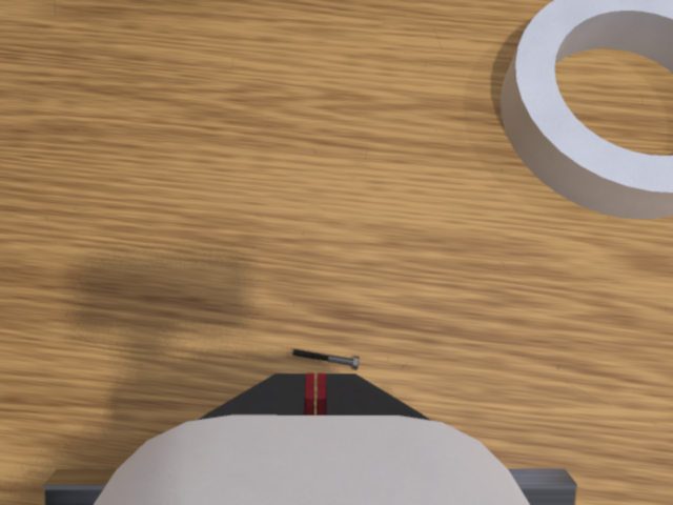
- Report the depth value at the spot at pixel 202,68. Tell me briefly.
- Roughly 27cm from the viewpoint.
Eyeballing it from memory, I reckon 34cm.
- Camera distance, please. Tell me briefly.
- Estimated at 27cm.
